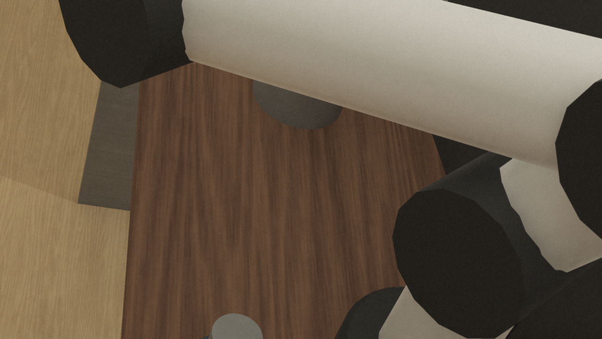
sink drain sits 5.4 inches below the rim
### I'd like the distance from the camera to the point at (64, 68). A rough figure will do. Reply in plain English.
The distance from the camera to the point at (64, 68) is 74 inches.

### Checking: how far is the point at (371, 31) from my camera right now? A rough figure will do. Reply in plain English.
The distance from the camera to the point at (371, 31) is 22 inches.

